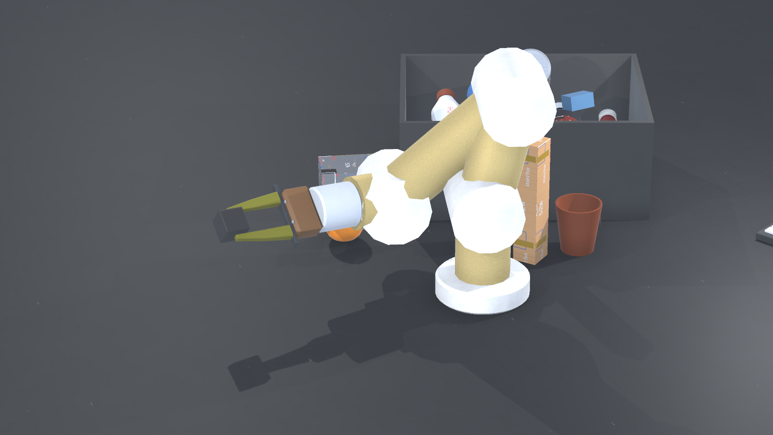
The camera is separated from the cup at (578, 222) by 3.2 metres.
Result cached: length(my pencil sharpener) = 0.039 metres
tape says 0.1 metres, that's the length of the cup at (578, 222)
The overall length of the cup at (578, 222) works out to 0.1 metres.
